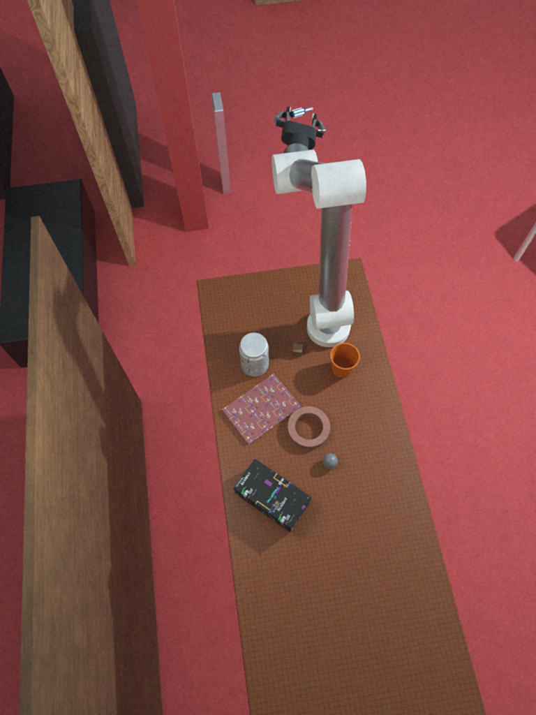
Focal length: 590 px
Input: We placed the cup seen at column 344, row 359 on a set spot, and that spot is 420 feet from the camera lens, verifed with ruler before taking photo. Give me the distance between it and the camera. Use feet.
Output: It looks closer to 5.5 feet, so I'd double-check that 420 feet.
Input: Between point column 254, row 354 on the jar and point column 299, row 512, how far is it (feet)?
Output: approximately 1.4 feet
